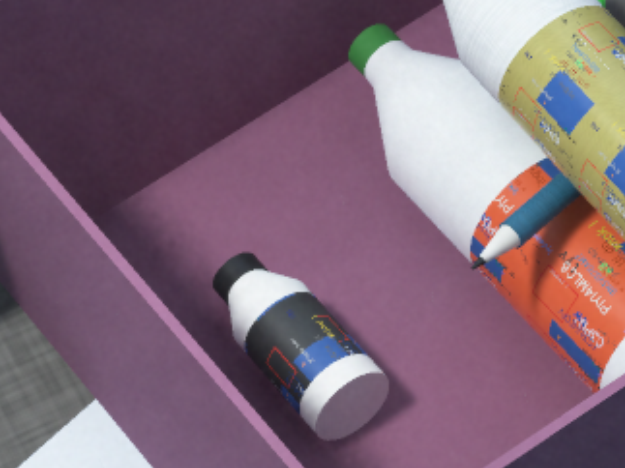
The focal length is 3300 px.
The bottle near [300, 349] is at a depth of 1.79m.
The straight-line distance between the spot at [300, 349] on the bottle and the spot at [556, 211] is 0.16m.
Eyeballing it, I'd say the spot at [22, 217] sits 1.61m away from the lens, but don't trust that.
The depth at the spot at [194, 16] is 1.85m.
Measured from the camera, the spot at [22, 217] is 1.75m away.
